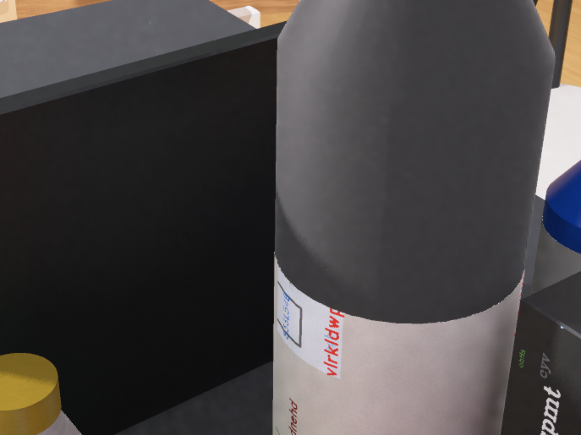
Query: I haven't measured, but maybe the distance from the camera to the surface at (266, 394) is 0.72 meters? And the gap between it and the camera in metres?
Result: 0.568 meters.
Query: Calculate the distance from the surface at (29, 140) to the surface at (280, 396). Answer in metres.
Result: 0.129 meters.
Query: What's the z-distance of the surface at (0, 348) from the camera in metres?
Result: 0.446 meters.
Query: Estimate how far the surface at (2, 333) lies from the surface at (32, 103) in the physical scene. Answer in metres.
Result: 0.109 meters.
